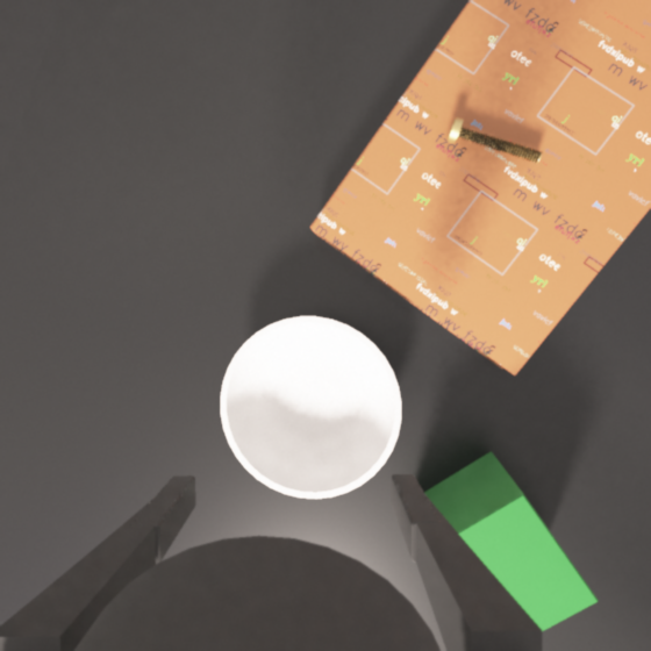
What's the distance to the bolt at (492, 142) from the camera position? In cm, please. 20
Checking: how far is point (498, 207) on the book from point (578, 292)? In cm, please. 5.7
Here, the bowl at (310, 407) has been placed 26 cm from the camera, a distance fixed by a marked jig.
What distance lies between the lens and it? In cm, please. 26
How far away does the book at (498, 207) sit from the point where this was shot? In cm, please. 22.2
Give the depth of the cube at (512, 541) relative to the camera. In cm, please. 19.5
